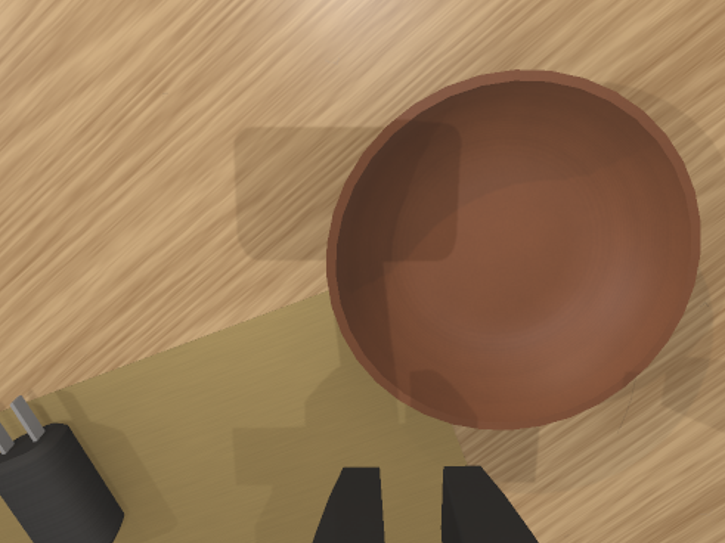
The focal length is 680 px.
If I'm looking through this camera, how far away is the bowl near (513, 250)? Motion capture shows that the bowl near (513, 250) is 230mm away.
That's given as 230mm.
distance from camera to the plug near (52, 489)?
Depth: 231mm.
